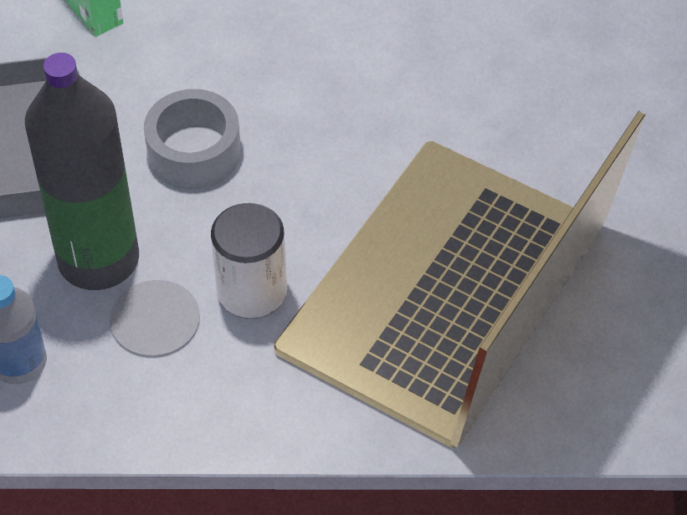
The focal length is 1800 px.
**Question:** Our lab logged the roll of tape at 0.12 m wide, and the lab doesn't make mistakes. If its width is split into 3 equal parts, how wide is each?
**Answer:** That comes to 0.04 m.

